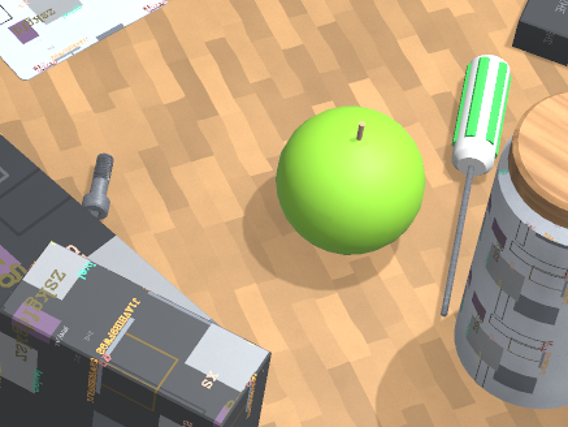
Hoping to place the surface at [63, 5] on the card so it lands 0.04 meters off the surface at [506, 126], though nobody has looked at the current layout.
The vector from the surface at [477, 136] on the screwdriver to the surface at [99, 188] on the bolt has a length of 0.17 meters.
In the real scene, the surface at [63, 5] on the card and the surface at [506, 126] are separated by 0.22 meters, point to point.
